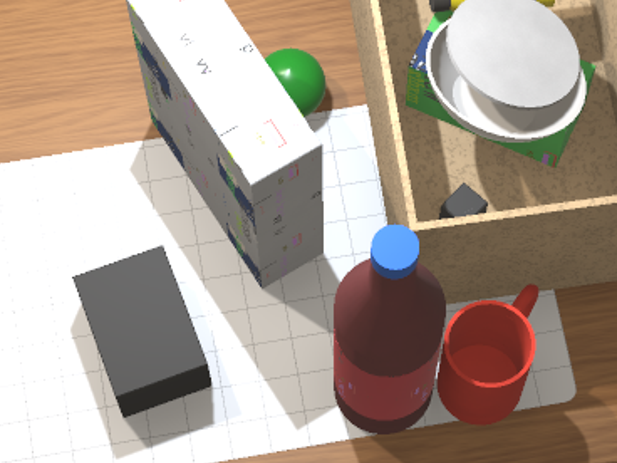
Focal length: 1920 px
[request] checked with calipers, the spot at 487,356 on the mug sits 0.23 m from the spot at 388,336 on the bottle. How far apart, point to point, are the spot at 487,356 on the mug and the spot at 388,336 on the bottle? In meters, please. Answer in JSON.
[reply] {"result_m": 0.23}
